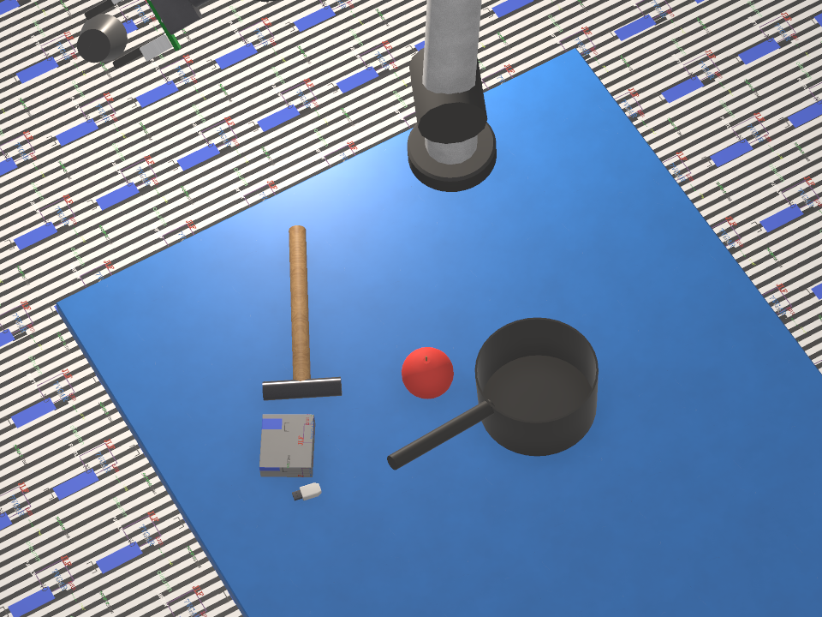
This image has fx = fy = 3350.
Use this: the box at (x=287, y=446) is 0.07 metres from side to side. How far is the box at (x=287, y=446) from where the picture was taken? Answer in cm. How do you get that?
True span = 7.0 cm, as given
Endpoints: (260, 446), (313, 446)
Apparent span = 313 - 260 = 53 px
Distance = focal length * true span / apparent span = 3350 * 7.0 / 53 = 442.5 cm
